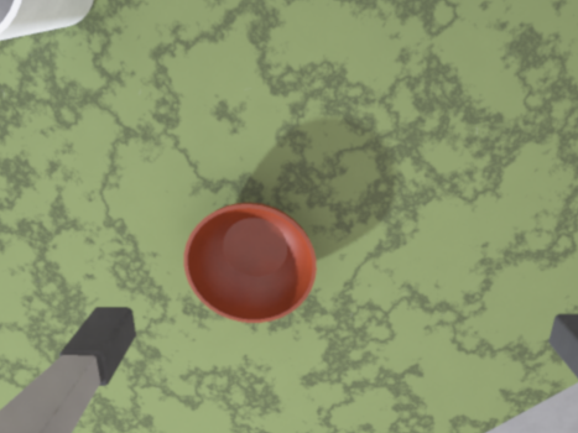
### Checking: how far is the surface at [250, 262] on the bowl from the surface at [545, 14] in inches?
11.1 inches

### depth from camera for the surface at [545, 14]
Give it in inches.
11.6 inches

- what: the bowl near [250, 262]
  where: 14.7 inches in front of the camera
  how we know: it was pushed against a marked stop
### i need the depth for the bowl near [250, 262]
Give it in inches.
14.7 inches

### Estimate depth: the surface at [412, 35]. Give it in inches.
12 inches

